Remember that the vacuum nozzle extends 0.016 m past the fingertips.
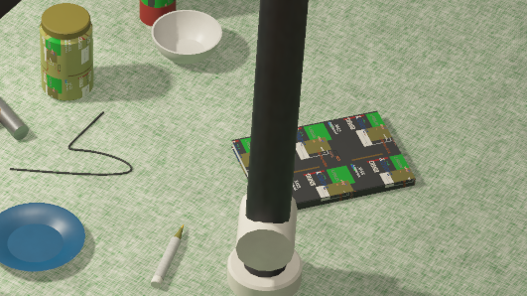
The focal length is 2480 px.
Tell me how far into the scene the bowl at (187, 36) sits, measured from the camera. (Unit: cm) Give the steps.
Physical span ~ 10.9 cm
Edge pixels: (152, 37), (220, 37)
Span in pixels = 220 - 152 = 68 px
Depth = focal length * physical span / span in pixels = 2480 * 10.9 / 68 = 397.5 cm
